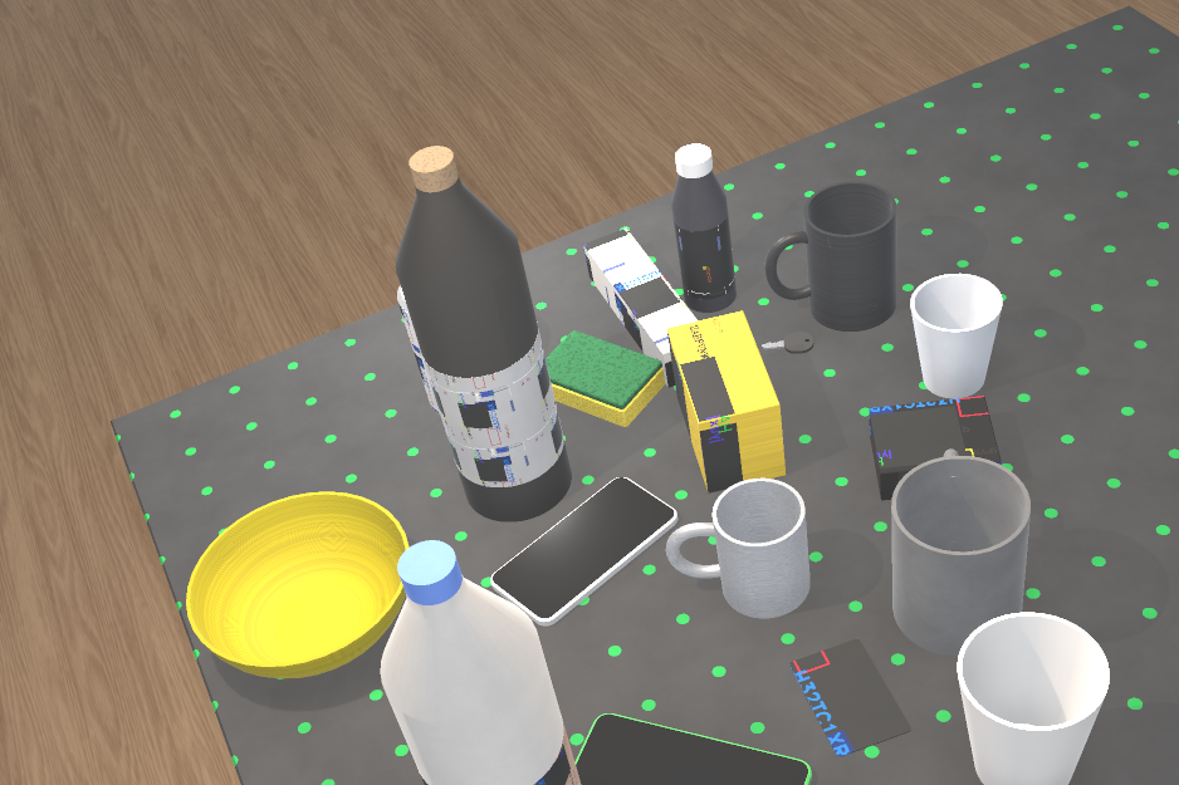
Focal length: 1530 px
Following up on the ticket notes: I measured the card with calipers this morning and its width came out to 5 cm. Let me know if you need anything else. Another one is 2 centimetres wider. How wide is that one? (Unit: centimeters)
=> 7 centimetres
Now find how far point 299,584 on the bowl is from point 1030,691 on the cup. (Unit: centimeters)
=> 52.8 centimetres
